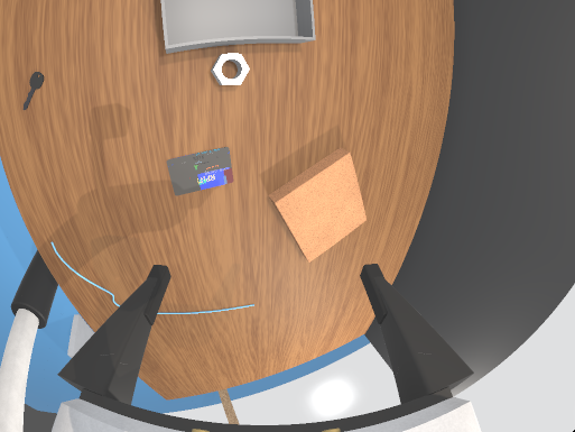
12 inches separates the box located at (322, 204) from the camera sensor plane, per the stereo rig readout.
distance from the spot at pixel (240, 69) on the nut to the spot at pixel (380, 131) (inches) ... 8.7
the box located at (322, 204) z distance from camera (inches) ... 12
